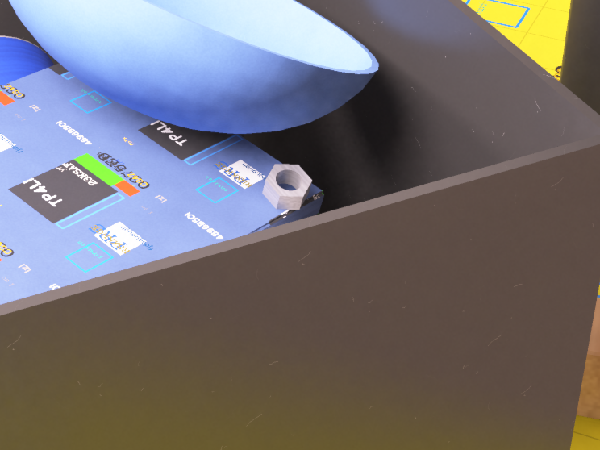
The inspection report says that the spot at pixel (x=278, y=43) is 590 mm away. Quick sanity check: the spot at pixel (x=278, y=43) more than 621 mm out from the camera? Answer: no
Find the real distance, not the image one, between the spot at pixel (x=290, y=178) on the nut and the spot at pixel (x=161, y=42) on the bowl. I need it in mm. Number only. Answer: 82
